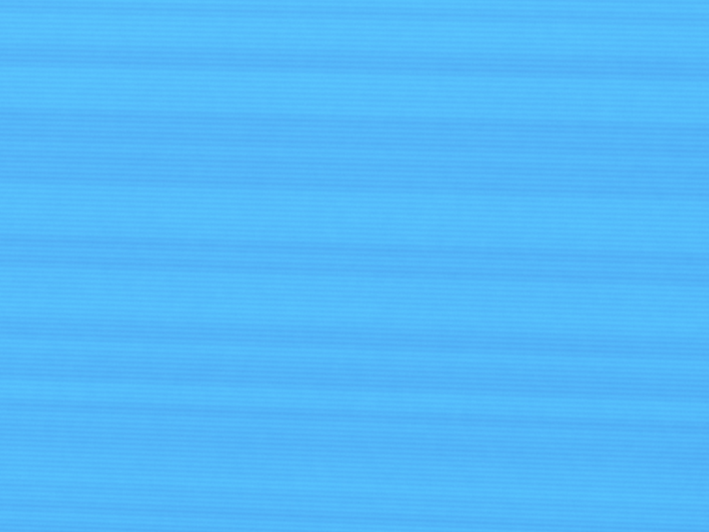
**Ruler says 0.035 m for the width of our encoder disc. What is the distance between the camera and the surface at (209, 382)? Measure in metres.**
The surface at (209, 382) has a depth from the camera of 0.206 m.

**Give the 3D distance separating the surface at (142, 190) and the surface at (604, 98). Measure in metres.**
The straight-line distance between the surface at (142, 190) and the surface at (604, 98) is 0.052 m.

